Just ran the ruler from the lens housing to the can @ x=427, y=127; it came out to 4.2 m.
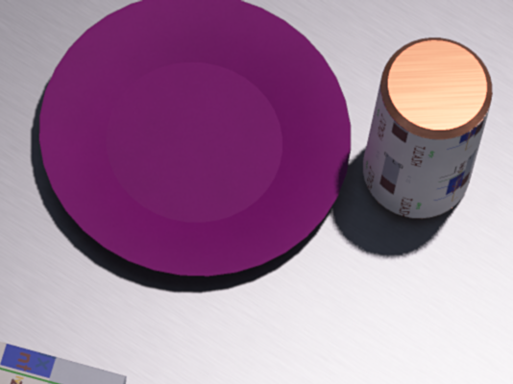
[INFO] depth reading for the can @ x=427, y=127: 4.2 m
